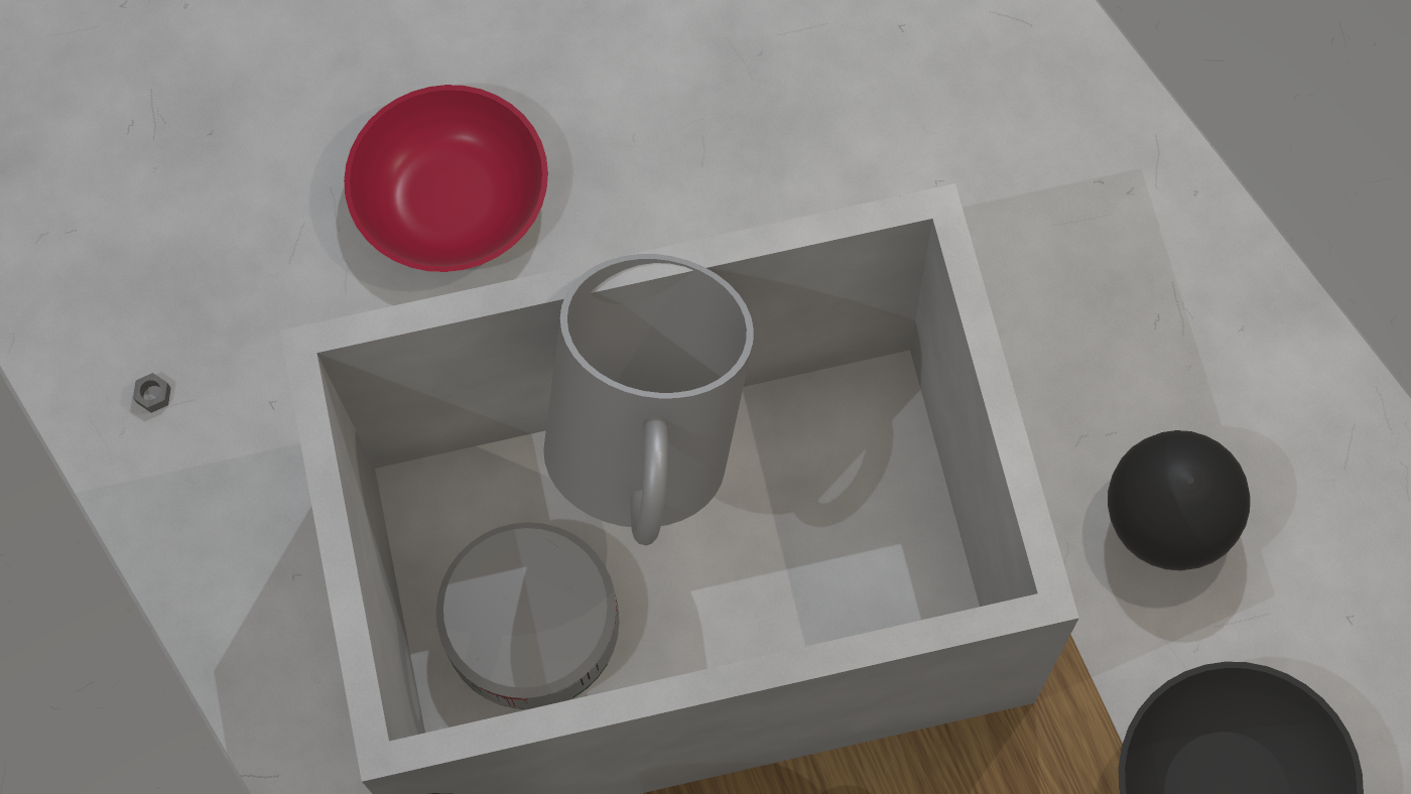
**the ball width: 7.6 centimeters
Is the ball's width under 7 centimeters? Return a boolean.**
False

